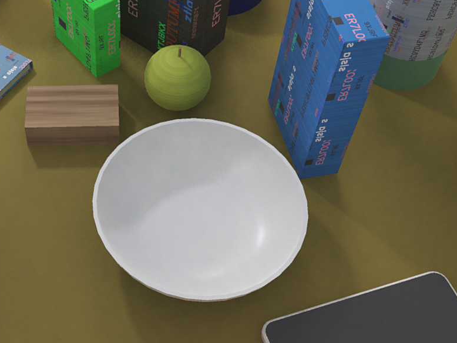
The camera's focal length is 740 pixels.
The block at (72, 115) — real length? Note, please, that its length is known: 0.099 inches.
That 0.099 inches doesn't fit this picture. I'd estimate 3.2 inches.
